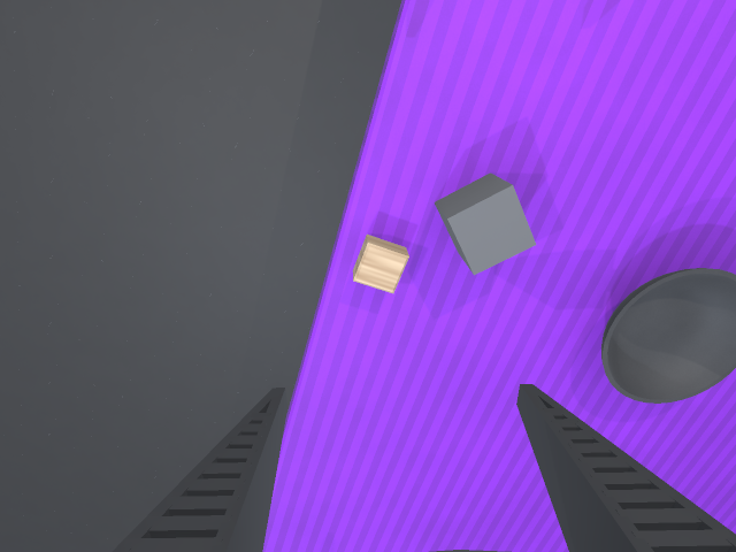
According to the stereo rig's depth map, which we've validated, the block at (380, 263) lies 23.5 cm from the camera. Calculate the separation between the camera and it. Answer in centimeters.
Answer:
23.5
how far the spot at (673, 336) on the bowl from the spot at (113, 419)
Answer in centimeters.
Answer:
116
